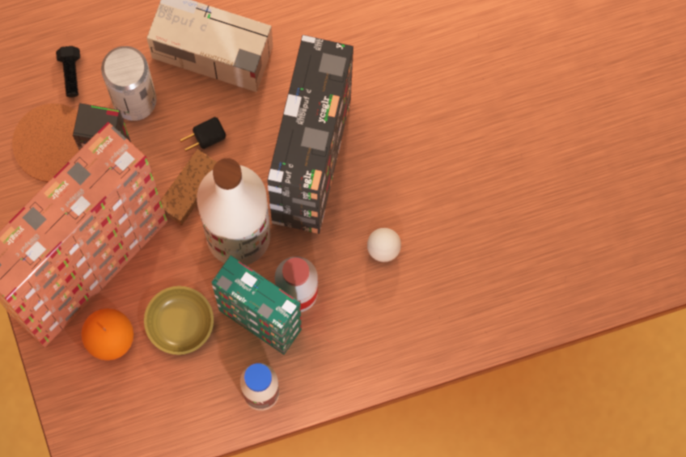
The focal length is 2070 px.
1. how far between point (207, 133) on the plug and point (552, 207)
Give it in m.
0.42 m
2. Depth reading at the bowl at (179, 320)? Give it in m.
2.41 m
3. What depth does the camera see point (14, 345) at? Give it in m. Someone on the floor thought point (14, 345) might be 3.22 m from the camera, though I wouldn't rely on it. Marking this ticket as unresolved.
3.27 m
